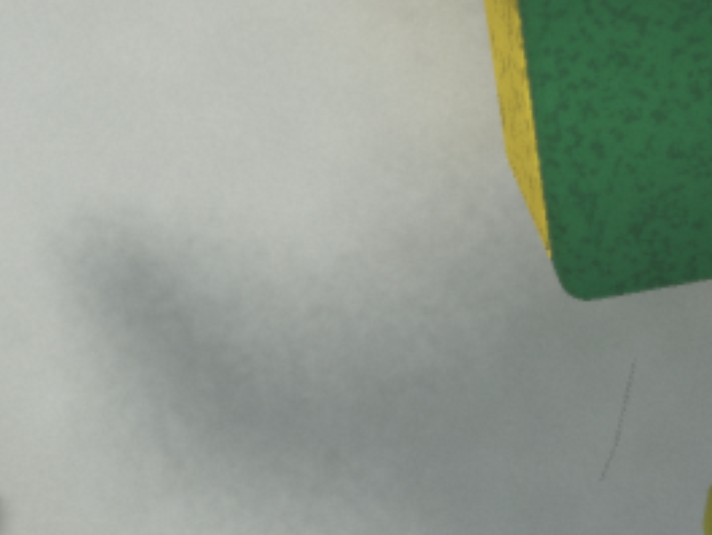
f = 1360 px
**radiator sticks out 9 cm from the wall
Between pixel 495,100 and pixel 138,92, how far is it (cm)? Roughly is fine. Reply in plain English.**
Close to 5 cm.

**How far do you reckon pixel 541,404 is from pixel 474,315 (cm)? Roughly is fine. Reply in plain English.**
approx 2 cm

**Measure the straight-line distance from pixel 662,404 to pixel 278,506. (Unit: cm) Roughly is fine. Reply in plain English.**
approx 6 cm

